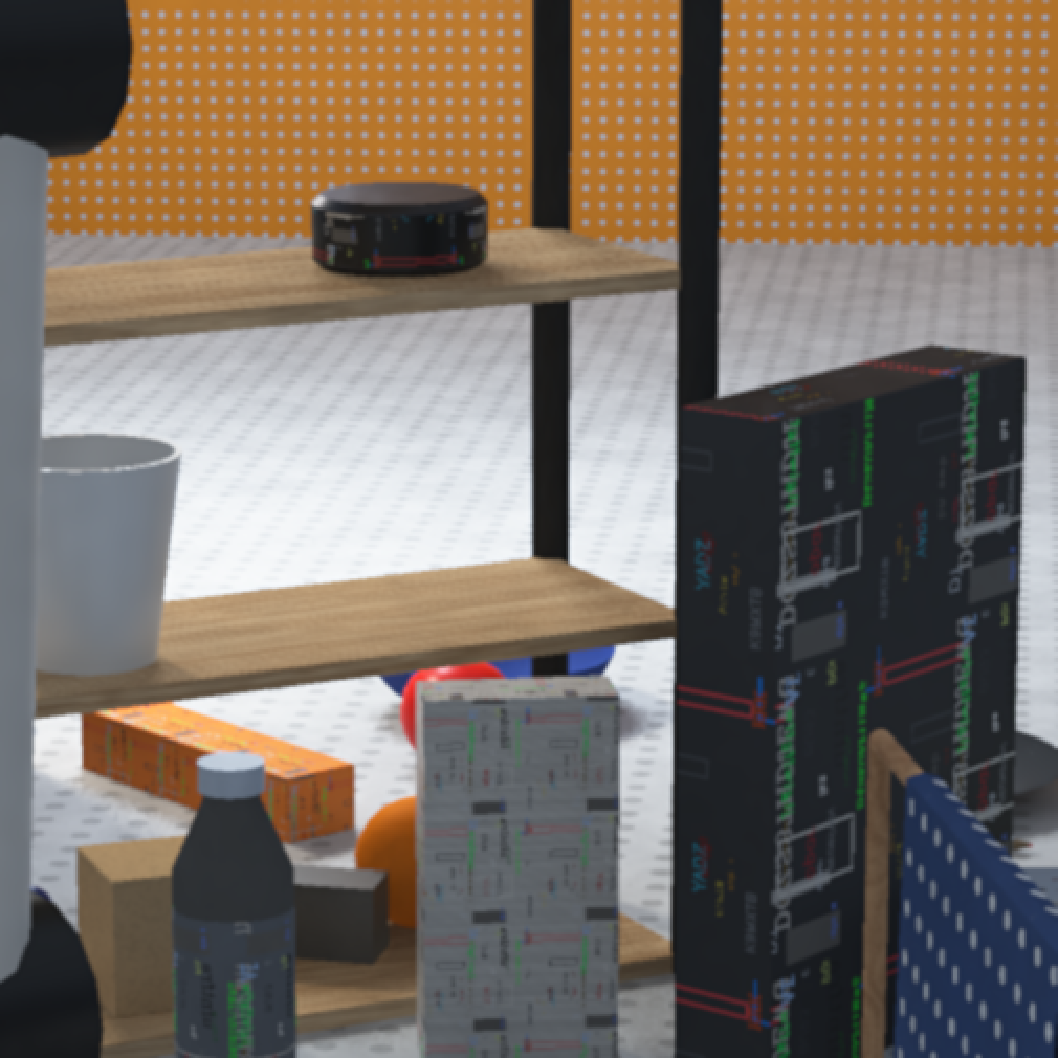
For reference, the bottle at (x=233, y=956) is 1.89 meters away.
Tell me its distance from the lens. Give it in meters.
1.89 meters
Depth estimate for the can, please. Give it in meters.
2.01 meters
